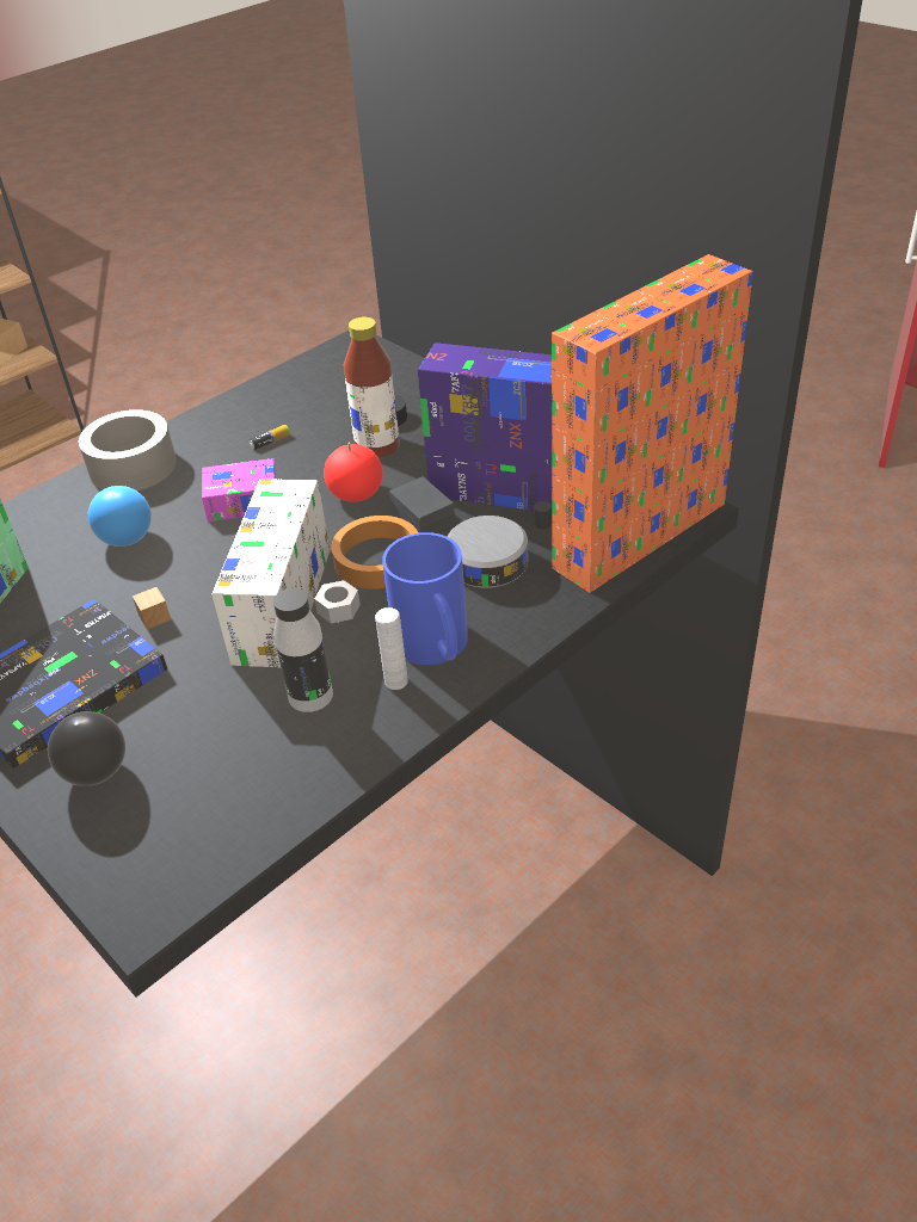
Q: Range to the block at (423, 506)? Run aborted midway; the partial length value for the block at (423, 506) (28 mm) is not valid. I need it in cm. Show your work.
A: True span ≈ 7.1 cm
Endpoints: (399, 487), (446, 528)
Span in the image = √((446 - 399)² + (528 - 487)²) = 62 px
Focal length ≈ 1130 px
Depth = focal length · true span / span in the image = 1130 · 7.1 / 62 = 129.4 cm
